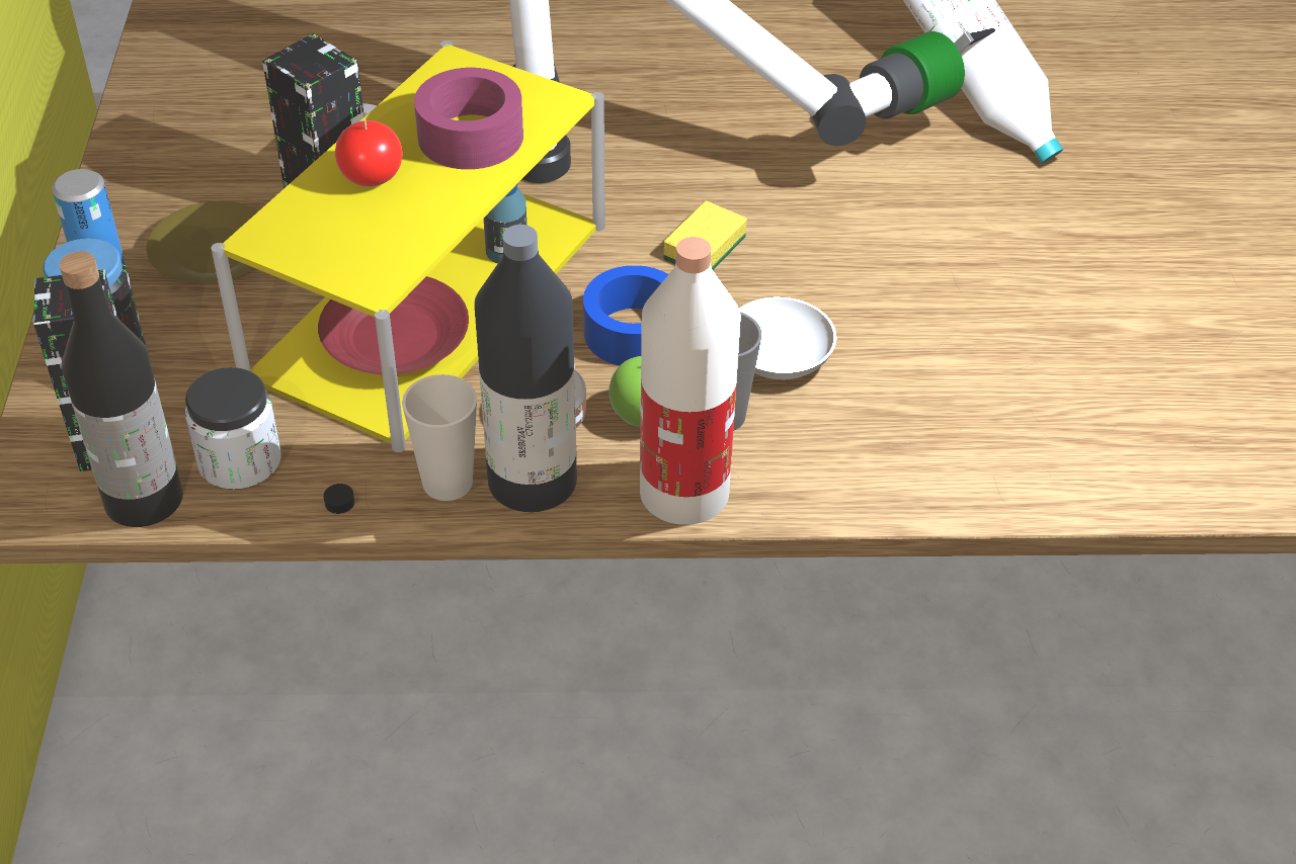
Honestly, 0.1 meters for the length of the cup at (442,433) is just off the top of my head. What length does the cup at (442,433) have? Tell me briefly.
Roughly 0.12 meters.

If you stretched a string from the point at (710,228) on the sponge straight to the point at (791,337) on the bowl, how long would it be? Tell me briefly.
About 0.17 meters.

